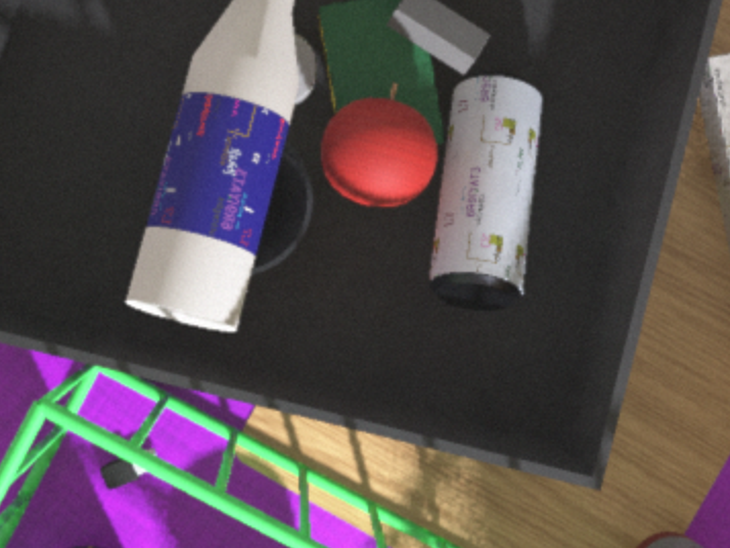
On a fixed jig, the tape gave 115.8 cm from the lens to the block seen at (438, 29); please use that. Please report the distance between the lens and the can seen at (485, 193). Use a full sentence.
The camera sees the can seen at (485, 193) at a depth of 114.2 cm.

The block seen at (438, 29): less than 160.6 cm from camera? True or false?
True.

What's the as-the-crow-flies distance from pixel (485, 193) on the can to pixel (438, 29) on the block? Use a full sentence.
As the crow flies, pixel (485, 193) on the can to pixel (438, 29) on the block is 13.5 cm.

